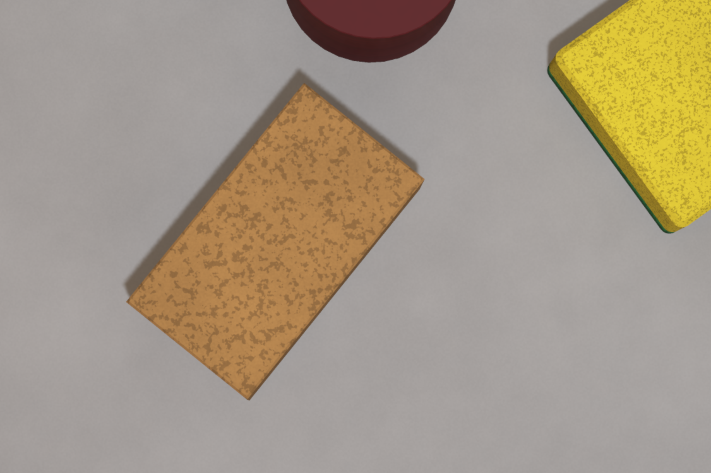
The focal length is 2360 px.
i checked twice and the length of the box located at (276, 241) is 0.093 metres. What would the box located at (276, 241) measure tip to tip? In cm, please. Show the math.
Physical size = 9.3 cm, as given
Answer: 9.3 cm
